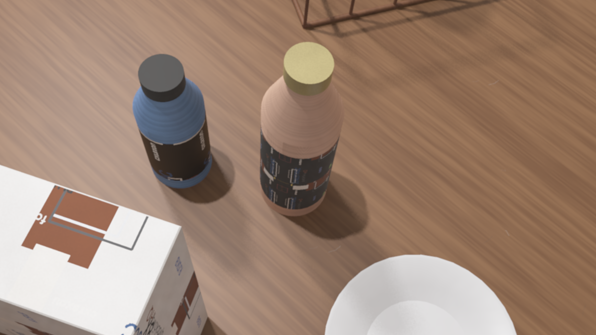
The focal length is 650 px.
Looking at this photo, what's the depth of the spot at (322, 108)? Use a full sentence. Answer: Measured from the camera, the spot at (322, 108) is 407 millimetres away.
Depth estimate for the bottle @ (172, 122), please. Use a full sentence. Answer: The bottle @ (172, 122) is at a depth of 451 millimetres.
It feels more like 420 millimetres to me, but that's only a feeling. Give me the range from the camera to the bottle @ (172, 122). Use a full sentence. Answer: The distance between the lens and the bottle @ (172, 122) is 451 millimetres.
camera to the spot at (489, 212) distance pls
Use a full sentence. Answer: The camera is separated from the spot at (489, 212) by 546 millimetres.
